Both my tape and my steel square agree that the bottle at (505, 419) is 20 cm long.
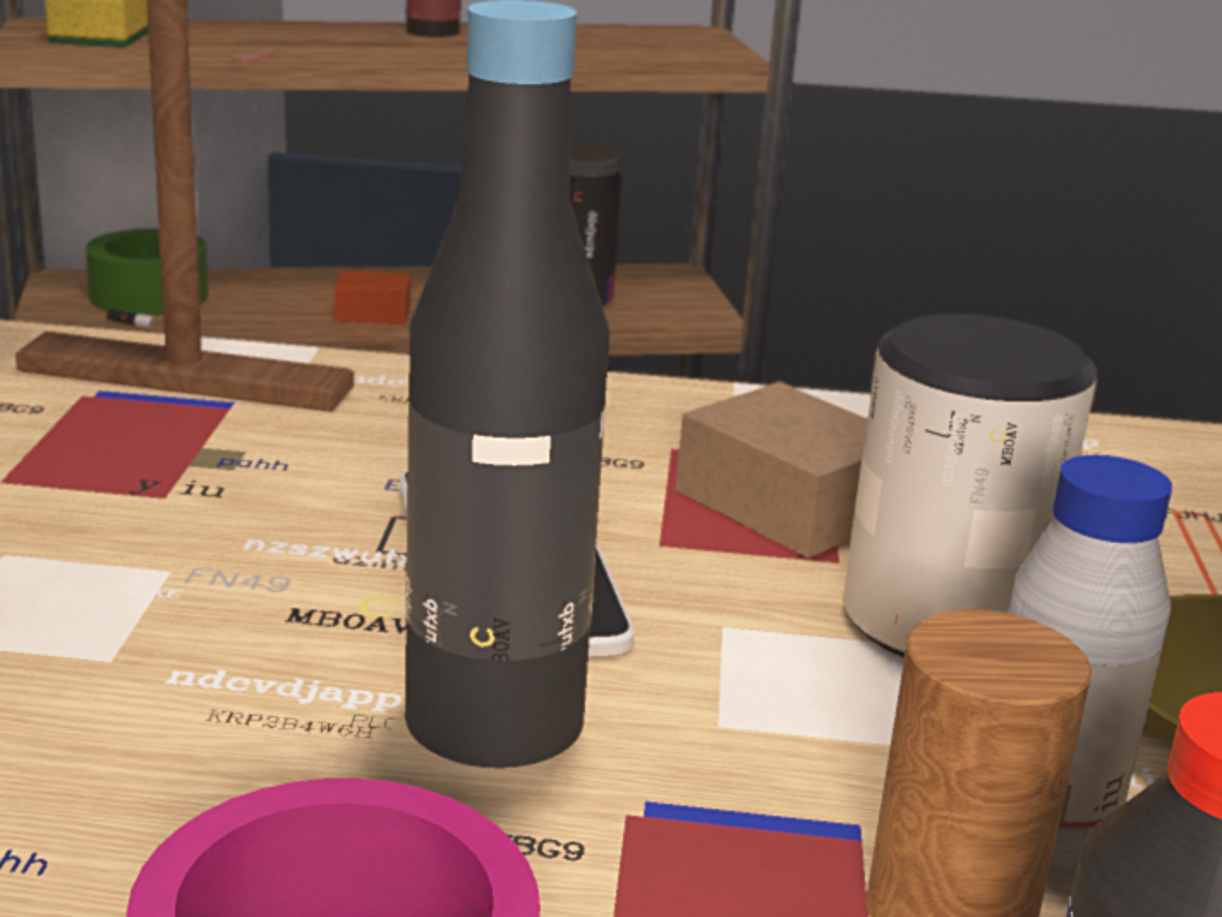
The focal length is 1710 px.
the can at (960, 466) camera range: 49 cm
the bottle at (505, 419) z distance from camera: 42 cm
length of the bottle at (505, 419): 20 cm
